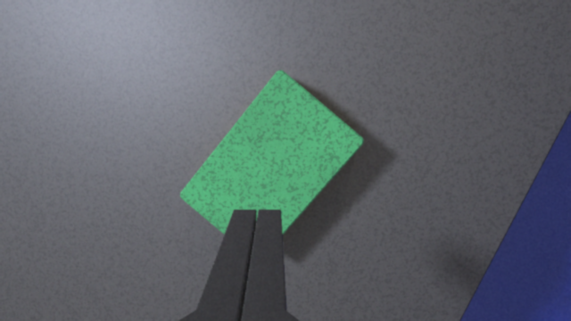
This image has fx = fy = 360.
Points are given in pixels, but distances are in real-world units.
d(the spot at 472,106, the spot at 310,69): 5 inches.
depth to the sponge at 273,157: 9 inches.
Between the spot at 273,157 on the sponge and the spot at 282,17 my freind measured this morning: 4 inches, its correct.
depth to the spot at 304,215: 11 inches.
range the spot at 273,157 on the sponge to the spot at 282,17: 4 inches.
